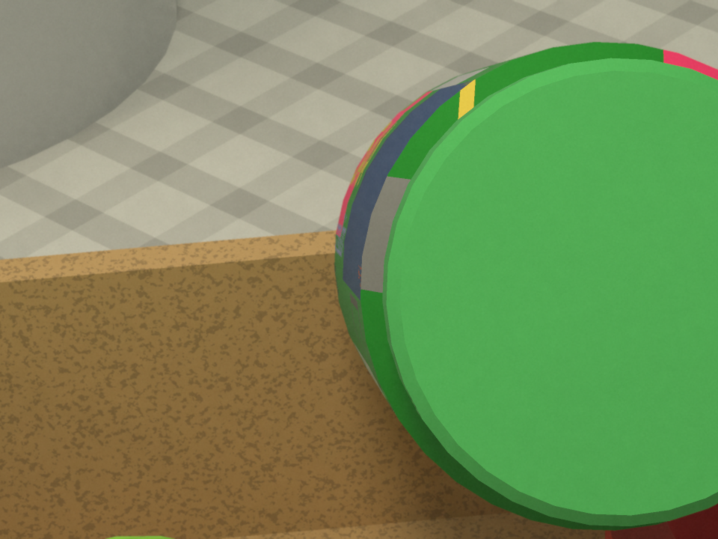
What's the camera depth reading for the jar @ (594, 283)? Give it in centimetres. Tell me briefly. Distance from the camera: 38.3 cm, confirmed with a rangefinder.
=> The stated value is 38.3 cm.
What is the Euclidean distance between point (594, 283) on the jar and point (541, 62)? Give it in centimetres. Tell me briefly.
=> It comes to 3.5 cm.
